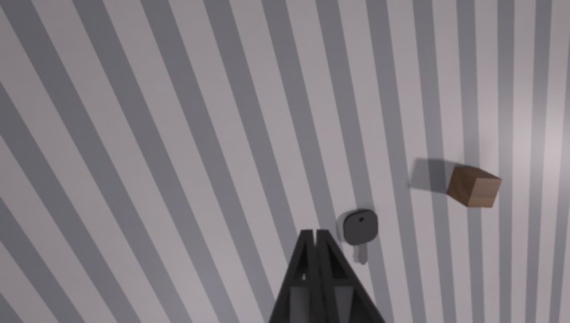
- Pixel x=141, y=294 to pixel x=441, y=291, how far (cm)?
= 24.9
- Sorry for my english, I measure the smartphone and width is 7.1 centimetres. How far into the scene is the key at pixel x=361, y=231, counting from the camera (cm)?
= 26.3
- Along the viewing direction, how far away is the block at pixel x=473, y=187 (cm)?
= 25
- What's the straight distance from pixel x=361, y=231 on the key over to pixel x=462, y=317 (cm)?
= 16.2
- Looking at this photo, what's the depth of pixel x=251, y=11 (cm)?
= 19.5
